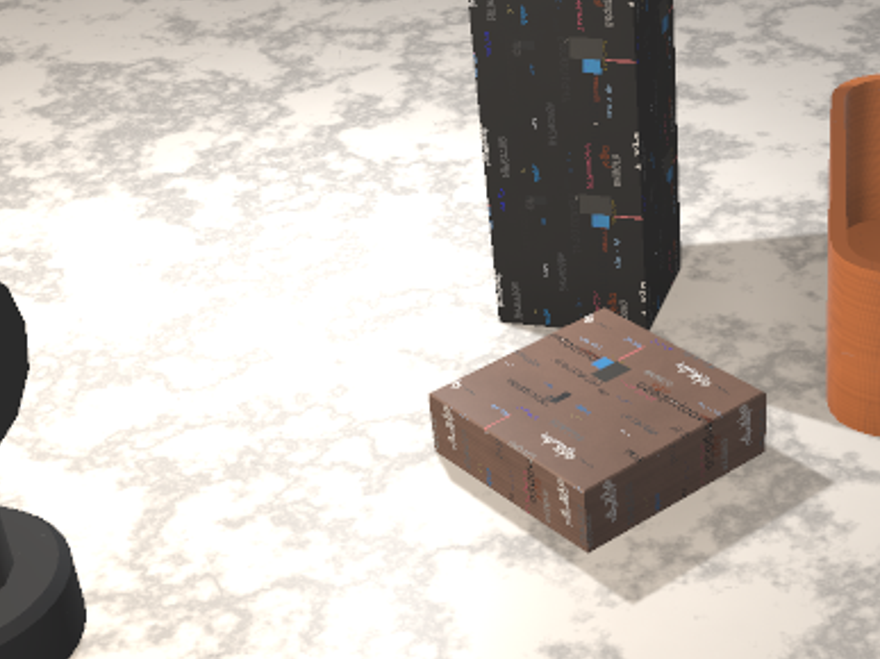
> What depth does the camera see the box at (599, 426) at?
about 74.3 cm
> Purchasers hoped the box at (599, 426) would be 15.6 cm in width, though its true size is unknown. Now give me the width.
about 10.8 cm
